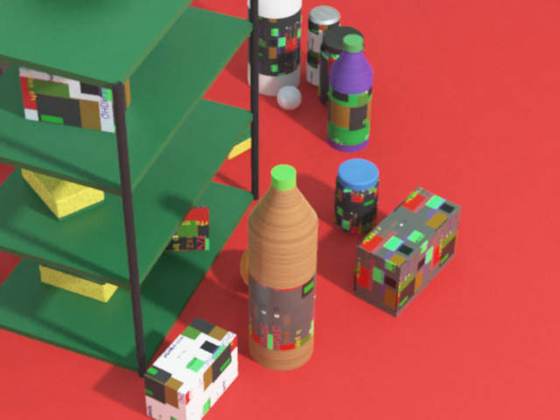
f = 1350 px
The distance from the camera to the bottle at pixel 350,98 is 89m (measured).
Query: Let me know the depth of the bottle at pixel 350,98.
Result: 89m can't be right. It looks like about 2.08m.
